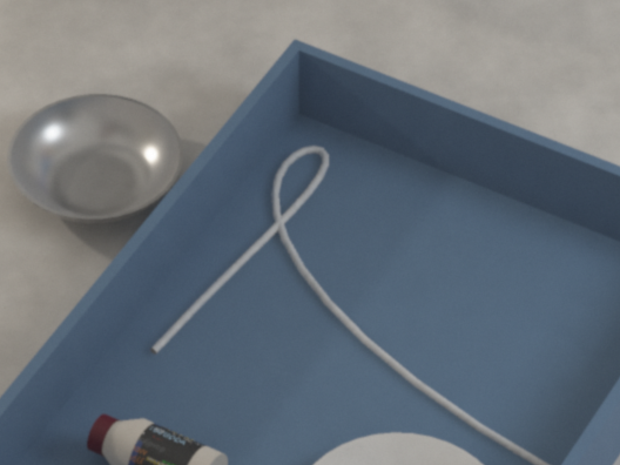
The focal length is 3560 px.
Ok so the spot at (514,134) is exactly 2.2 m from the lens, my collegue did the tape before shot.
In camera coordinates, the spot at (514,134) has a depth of 2.2 m.
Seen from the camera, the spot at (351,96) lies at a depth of 2.25 m.
